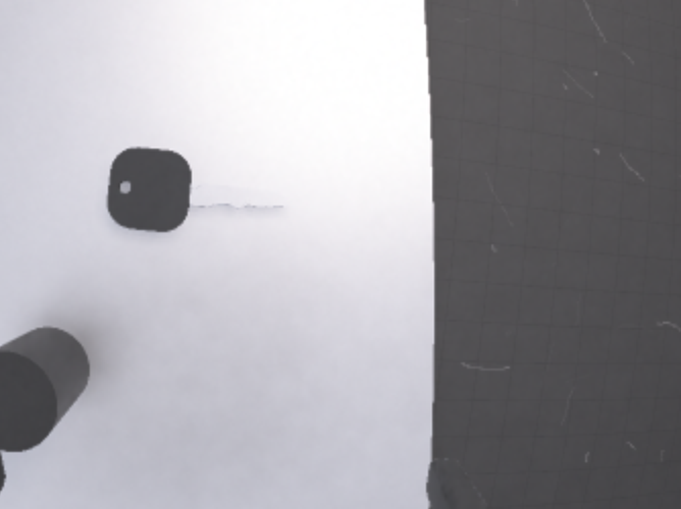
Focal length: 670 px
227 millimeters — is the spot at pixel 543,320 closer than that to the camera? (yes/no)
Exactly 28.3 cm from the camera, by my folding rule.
no
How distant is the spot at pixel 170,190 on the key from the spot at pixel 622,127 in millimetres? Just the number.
204
